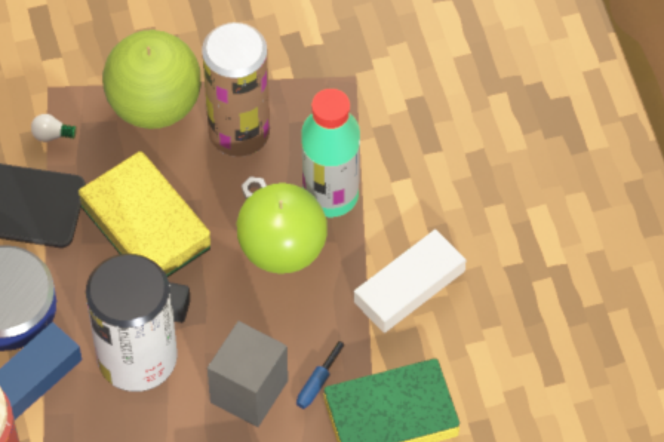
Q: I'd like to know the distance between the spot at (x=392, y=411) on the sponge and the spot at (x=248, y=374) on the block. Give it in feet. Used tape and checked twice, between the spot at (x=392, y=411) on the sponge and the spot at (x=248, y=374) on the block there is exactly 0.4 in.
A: 0.4 in can't be right. It looks like about 0.4 feet.
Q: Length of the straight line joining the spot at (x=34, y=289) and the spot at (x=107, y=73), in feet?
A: 0.7 feet.
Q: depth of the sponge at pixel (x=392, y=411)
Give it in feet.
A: 6.9 feet.
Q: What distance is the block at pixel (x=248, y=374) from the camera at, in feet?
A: 6.8 feet.
